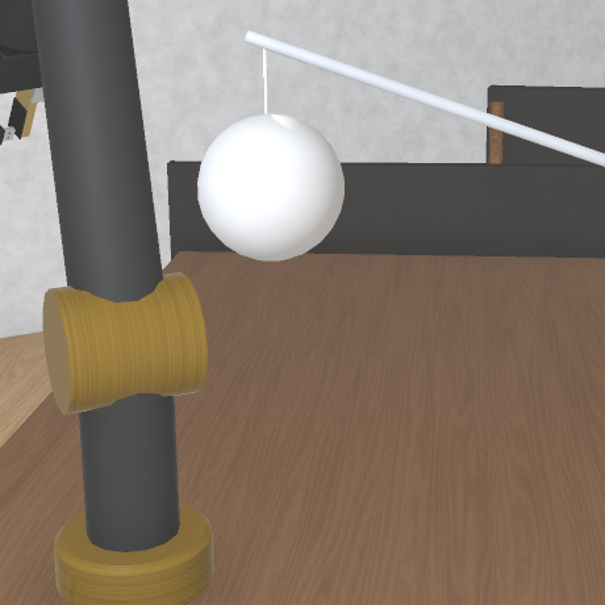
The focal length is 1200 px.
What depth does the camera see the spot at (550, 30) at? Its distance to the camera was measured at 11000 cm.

I think there's been a mix-up: it looks like 423.2 cm, not 11000 cm.

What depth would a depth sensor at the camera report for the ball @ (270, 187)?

49.9 cm

